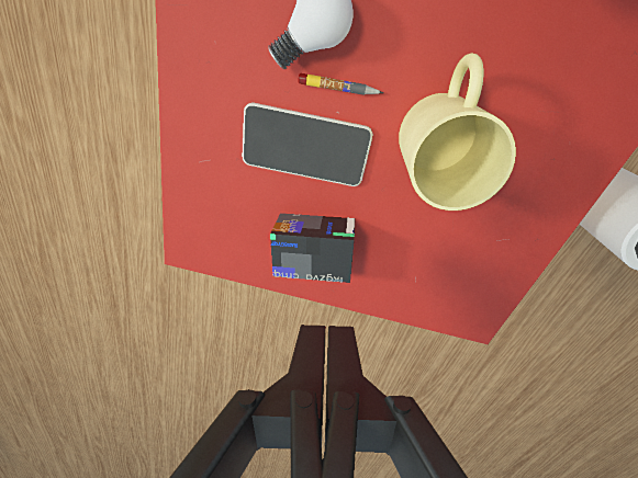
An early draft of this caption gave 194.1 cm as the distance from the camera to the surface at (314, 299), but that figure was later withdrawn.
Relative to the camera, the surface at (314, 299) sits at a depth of 50.9 cm.
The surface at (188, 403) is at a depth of 207.4 cm.
